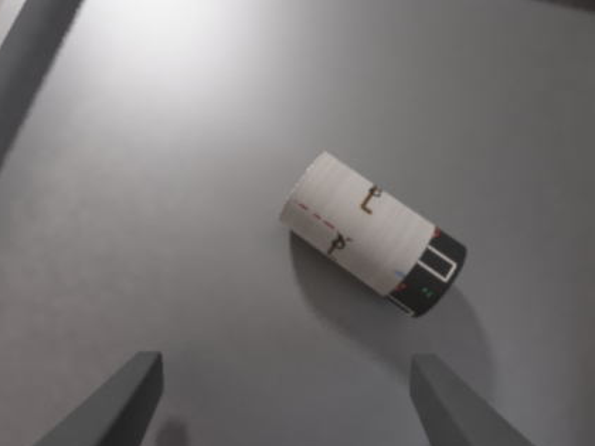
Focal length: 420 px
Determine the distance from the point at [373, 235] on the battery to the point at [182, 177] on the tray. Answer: 2.7 inches.
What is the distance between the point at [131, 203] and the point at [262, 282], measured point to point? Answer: 2 inches.
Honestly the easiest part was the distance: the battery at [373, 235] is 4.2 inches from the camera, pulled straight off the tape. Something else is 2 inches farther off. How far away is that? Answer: 6.2 inches.
